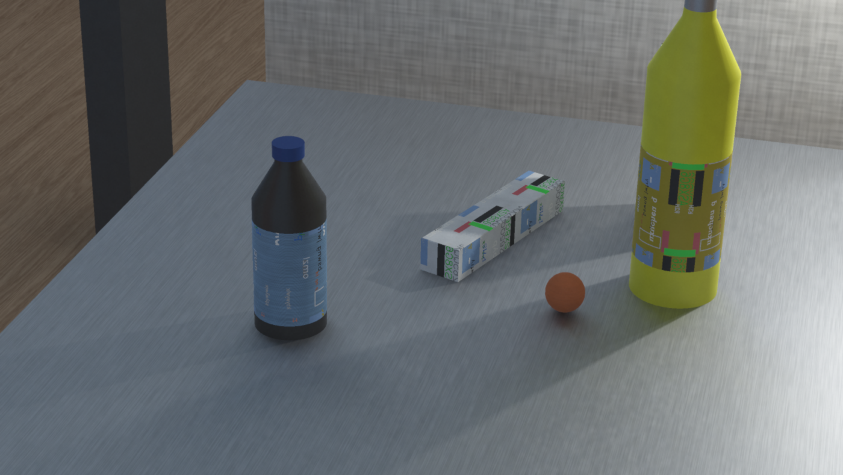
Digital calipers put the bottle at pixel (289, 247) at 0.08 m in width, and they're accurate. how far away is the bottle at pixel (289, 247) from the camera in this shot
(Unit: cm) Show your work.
Physical span ≈ 8.0 cm (your figure)
Opposite edges: (252, 238), (326, 237)
Apparent span = √((326 − 252)² + (238 − 237)²) = 74 px
Focal length ≈ 1720 px
Distance = focal length × physical span / apparent span = 1720 × 8.0 / 74 = 185.9 cm
